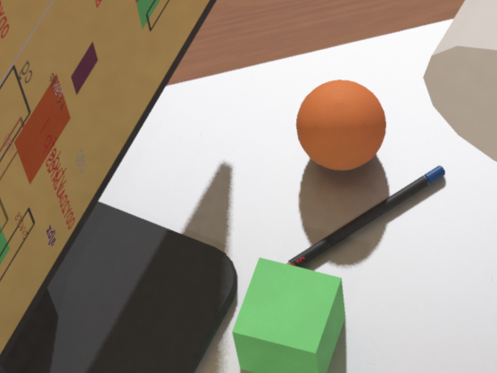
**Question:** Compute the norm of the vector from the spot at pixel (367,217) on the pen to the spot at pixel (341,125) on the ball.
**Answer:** ~62 mm

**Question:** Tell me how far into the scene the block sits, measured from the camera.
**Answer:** ~1173 mm

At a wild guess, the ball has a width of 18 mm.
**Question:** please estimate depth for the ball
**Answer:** ~1232 mm

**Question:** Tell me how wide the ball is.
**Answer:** ~55 mm

